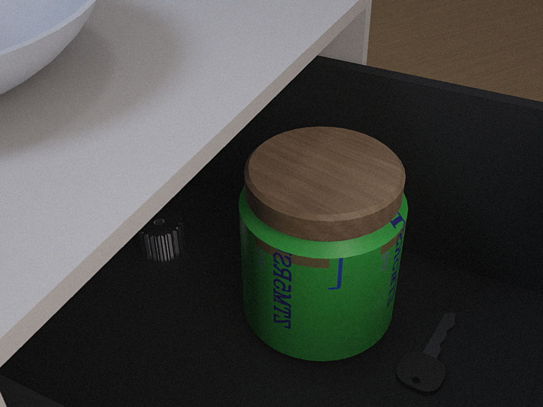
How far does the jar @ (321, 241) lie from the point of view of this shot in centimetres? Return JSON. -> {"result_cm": 27.9}
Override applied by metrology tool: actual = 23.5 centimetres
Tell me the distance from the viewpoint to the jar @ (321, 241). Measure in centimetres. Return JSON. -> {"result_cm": 23.5}
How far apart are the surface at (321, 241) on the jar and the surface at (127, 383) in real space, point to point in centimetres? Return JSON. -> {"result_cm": 10.3}
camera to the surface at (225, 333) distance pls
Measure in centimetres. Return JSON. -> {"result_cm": 28.9}
